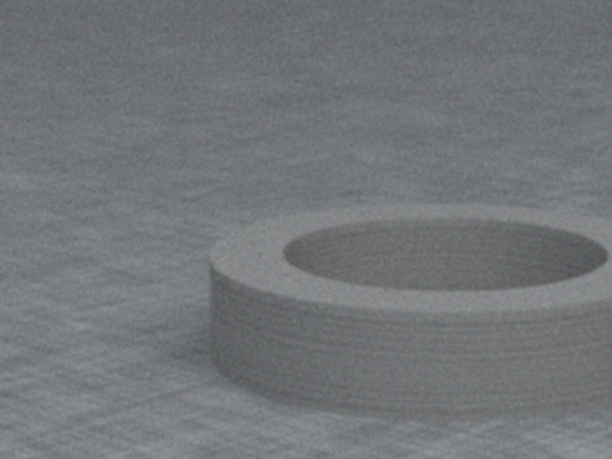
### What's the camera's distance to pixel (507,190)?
~67.5 centimeters

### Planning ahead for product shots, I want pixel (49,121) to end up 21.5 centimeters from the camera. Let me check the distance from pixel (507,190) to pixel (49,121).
~21.3 centimeters

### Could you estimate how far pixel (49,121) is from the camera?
~80.9 centimeters

